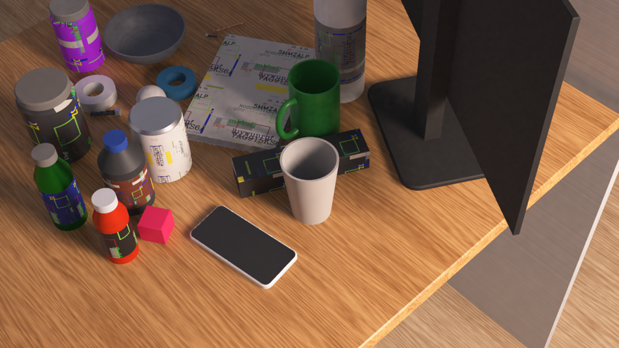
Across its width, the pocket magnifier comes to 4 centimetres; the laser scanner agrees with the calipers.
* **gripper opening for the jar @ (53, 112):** 8 centimetres.
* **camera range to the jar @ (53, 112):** 113 centimetres.
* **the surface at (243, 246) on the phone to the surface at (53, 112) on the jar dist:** 32 centimetres.
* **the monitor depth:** 100 centimetres.
